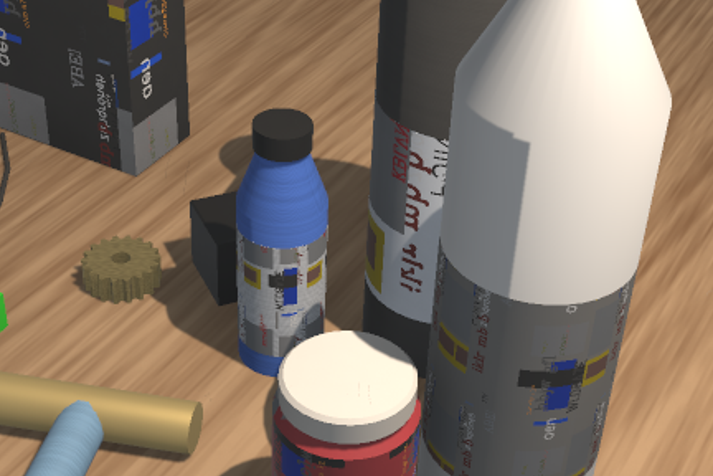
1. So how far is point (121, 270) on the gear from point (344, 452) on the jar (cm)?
~25.3 cm
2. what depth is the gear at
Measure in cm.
~75 cm
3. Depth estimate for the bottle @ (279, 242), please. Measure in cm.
~66 cm
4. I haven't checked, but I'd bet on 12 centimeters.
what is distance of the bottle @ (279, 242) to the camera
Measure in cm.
~66 cm
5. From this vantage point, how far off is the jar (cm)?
~55.9 cm
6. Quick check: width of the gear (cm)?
~4.4 cm
